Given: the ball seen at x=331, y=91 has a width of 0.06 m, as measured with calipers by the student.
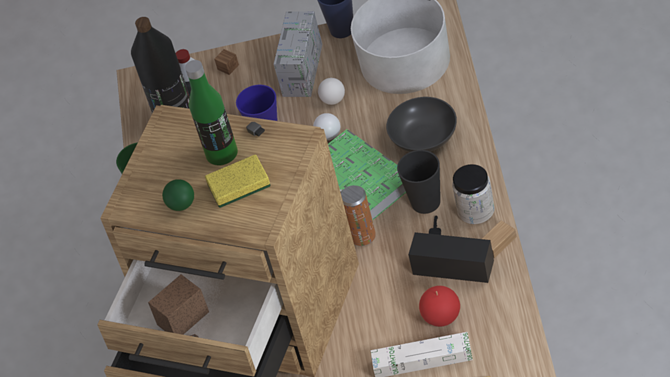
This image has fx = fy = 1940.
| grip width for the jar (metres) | 0.08 |
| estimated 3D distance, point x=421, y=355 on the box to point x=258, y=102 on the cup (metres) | 0.83 |
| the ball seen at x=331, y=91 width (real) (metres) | 0.06 |
